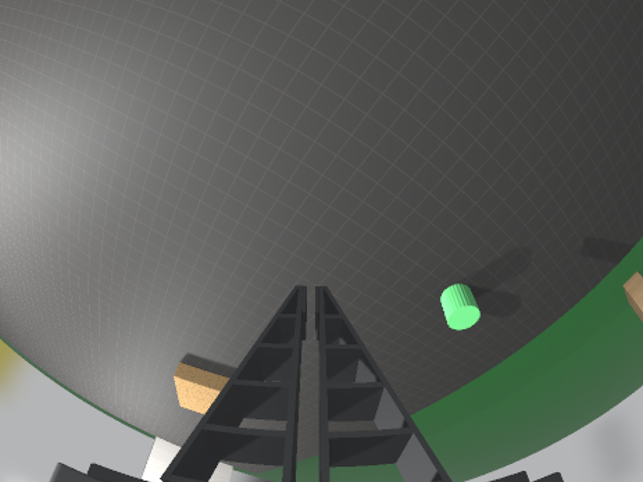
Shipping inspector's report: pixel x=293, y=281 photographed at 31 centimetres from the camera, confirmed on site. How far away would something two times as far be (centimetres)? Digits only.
62

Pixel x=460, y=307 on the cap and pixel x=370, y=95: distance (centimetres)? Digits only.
21.1

